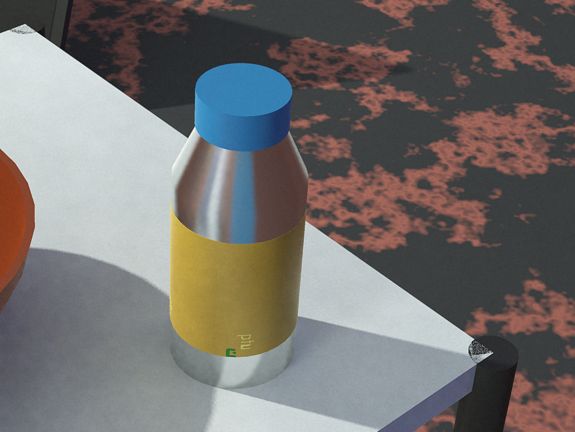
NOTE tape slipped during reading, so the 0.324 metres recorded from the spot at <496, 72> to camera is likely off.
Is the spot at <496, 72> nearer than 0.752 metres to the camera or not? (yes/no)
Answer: No.
